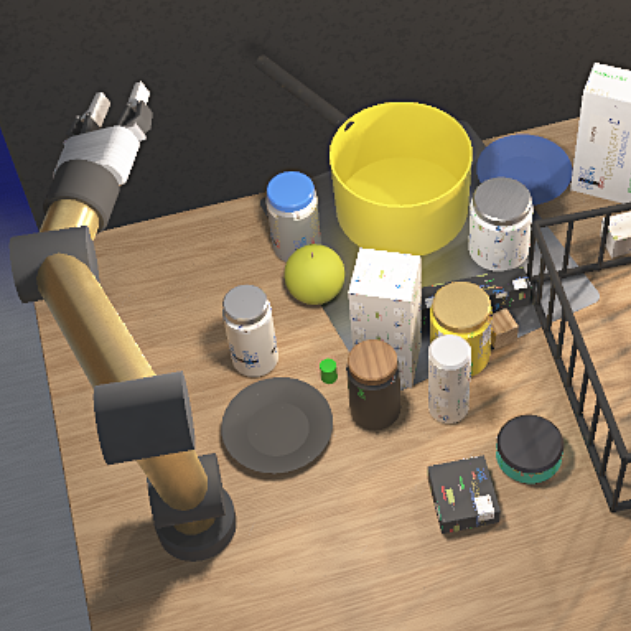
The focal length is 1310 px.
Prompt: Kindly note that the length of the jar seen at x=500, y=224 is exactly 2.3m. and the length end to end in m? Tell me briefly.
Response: I think there's been a mix-up: it looks like 0.13m, not 2.3m.

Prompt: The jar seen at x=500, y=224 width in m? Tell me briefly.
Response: 0.08m

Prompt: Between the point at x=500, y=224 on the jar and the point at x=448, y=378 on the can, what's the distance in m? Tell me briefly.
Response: Estimated: 0.26m.

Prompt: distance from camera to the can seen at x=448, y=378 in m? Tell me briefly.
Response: About 1.62m from the camera.

